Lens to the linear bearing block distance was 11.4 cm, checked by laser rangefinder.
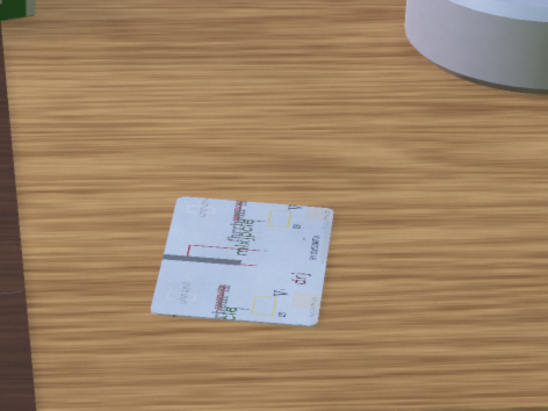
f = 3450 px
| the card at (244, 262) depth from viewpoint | 114.2 cm |
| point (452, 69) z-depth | 128.4 cm |
